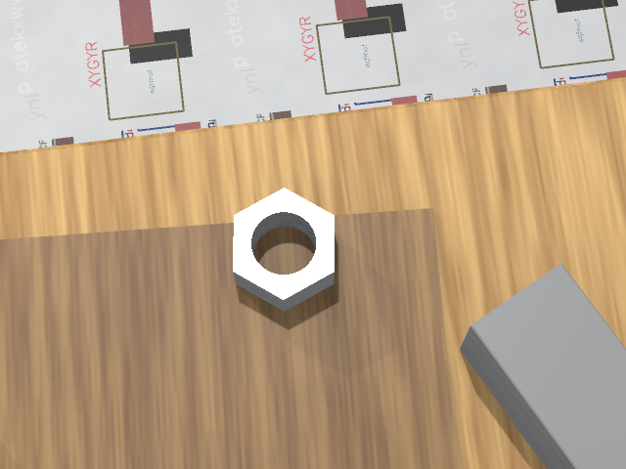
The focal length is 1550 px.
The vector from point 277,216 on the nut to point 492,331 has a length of 0.081 metres.
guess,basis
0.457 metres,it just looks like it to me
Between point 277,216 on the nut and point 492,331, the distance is 0.081 metres.
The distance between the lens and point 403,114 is 0.525 metres.
